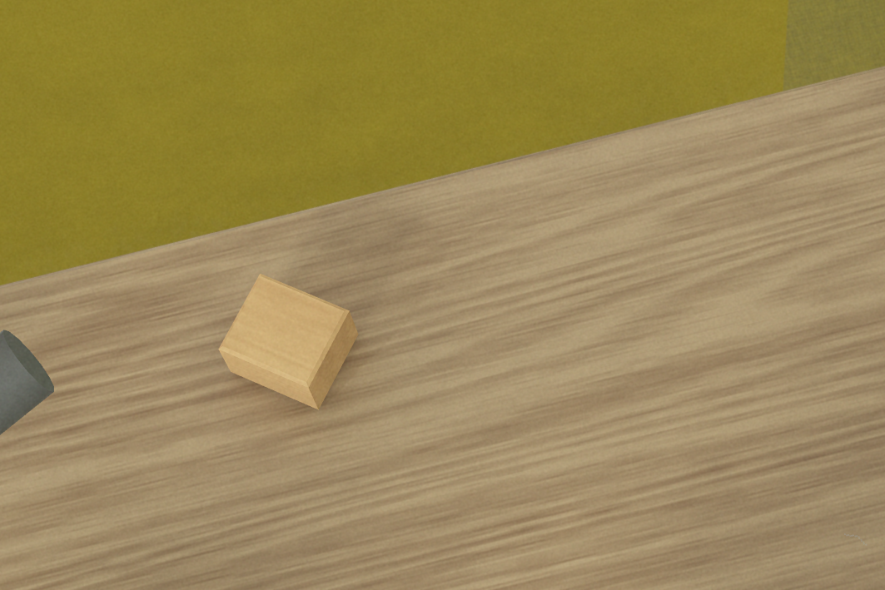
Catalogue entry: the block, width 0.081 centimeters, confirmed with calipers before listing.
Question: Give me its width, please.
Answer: Roughly 3.4 centimeters. The 0.081 centimeters figure must have the wrong number or unit.

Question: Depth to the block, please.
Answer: Approx. 66.2 centimeters.

